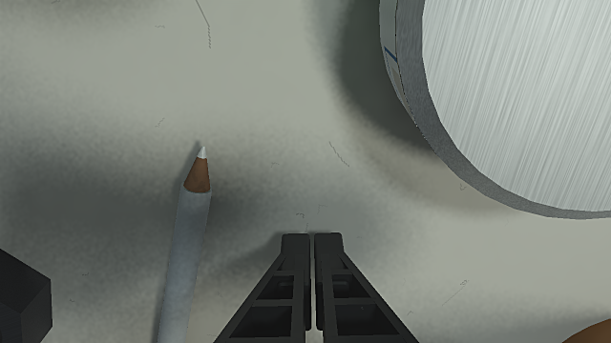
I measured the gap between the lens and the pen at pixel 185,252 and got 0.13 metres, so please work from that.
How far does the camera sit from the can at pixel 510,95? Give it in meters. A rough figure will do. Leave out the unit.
0.09
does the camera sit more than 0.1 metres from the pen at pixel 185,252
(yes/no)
Yes.
